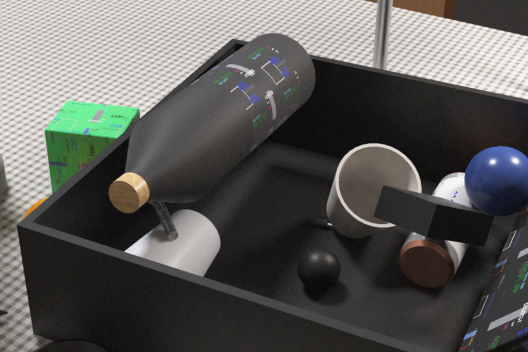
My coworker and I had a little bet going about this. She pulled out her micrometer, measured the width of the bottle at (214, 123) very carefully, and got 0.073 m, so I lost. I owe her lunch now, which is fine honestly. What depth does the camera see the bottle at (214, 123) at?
Approximately 0.741 m.

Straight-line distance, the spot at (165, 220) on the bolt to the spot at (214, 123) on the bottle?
Approximately 0.084 m.

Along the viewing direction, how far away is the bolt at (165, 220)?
Approximately 0.75 m.

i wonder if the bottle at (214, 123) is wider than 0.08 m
No.

